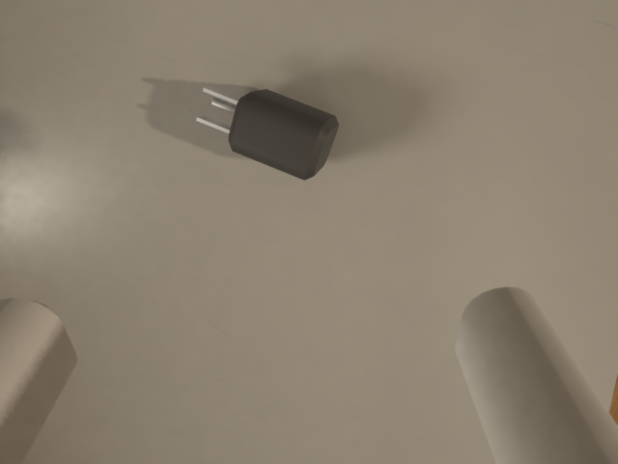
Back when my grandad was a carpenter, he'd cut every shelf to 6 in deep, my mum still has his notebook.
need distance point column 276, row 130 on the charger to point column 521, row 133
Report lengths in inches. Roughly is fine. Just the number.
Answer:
4
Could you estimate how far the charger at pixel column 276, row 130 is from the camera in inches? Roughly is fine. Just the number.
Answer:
7
